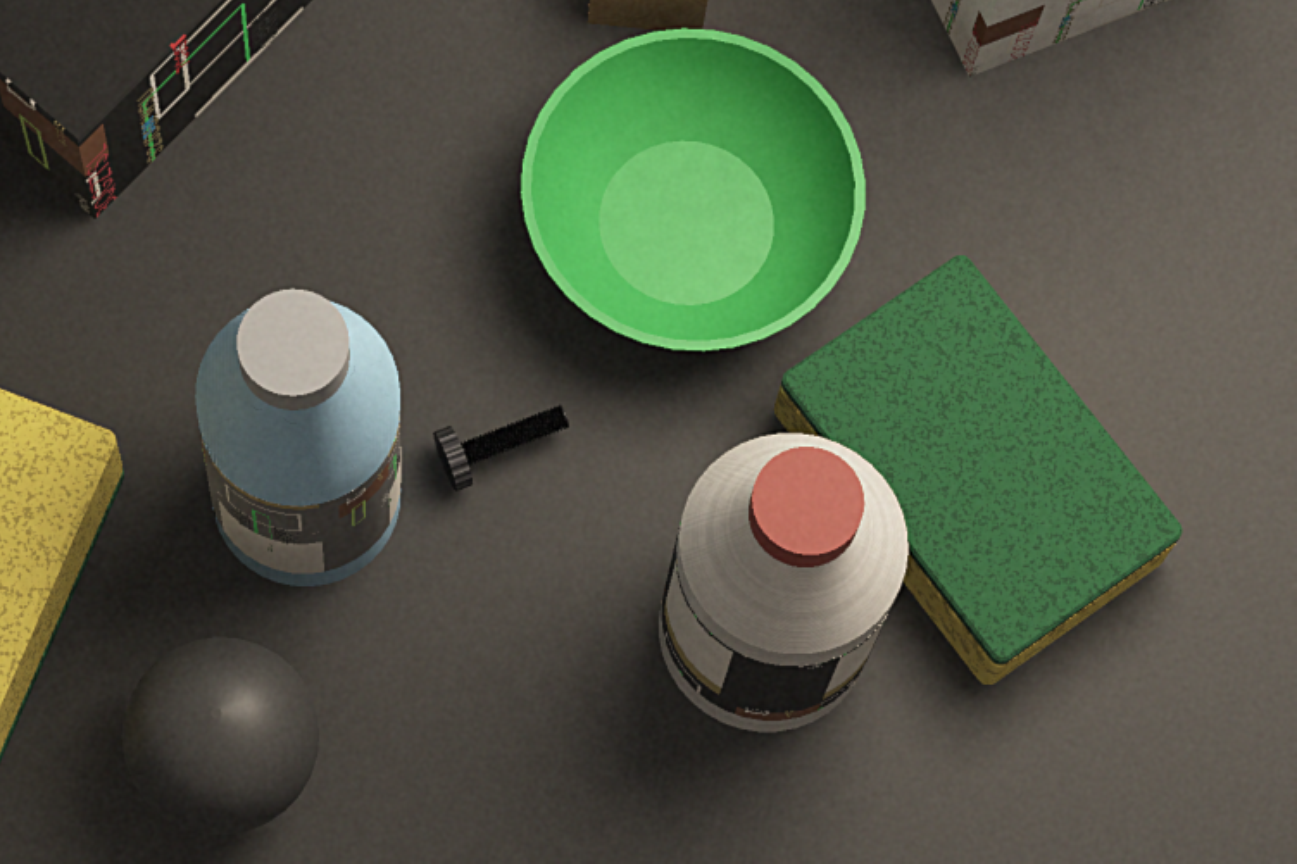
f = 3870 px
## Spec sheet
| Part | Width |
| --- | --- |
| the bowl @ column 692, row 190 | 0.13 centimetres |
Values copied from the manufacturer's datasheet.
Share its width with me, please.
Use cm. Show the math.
0.13 centimetres can't be right, so I'll go by the picture.
Depth ≈ 117.1 cm
Endpoints: (569, 75), (817, 303)
Size in pixels = √((817 - 569)² + (303 - 75)²) = 337 px
True size = depth × size in pixels / focal length = 117.1 × 337 / 3870 = 10.2 cm
